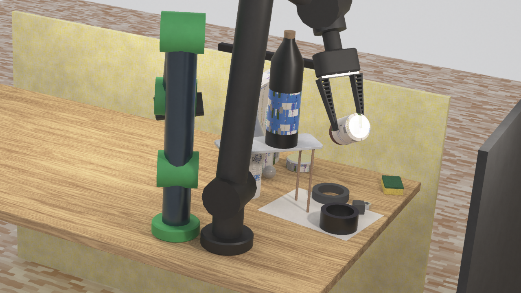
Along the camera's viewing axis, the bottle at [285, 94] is 2.59 m out.
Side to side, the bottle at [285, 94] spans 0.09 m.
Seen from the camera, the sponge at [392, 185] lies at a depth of 3.06 m.
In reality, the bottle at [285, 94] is 0.09 m wide.
